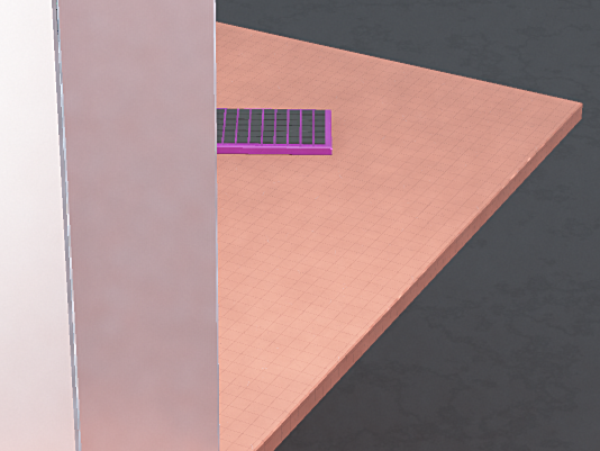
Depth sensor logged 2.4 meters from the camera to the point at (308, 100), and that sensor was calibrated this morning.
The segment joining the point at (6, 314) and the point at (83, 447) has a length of 0.15 meters.
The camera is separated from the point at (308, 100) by 2.4 meters.
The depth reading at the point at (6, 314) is 1.63 meters.
